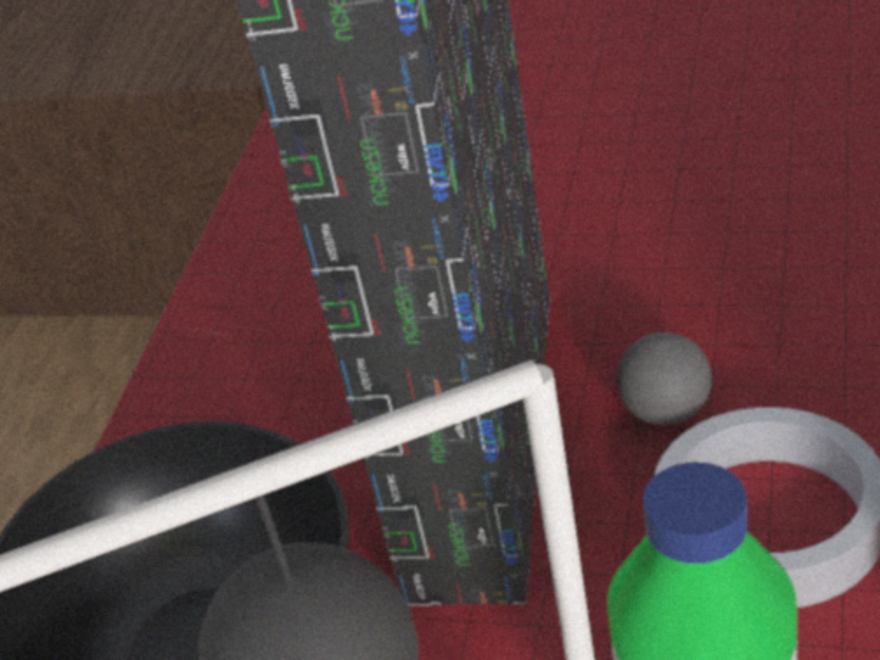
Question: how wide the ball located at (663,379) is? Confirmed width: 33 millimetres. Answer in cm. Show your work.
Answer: Physical span = 3.3 cm (from the question)
No estimate is needed, so the answer is 3.3 cm.
